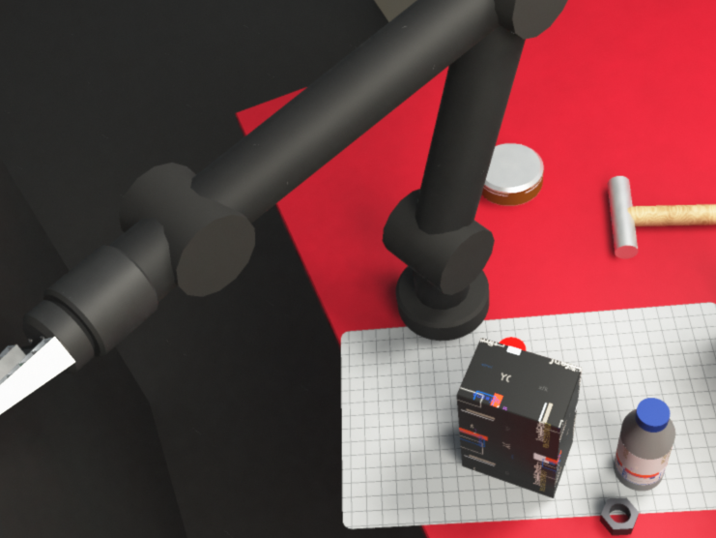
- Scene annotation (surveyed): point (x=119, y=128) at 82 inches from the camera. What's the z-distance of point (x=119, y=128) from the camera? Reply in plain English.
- The stated value is 82 inches.
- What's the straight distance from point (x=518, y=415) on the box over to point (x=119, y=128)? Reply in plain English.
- I get 60 inches.
